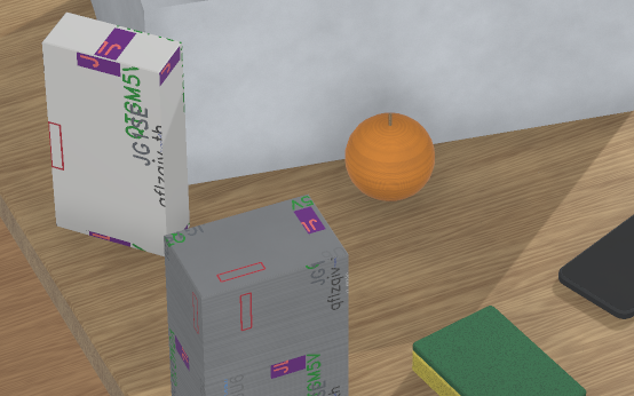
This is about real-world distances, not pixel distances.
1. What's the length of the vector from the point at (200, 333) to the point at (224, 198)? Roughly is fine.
32 centimeters
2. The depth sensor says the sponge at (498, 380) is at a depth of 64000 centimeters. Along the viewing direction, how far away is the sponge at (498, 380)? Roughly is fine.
Roughly 212 centimeters. The 64000 centimeters figure must have the wrong number or unit.
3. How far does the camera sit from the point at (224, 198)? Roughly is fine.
231 centimeters
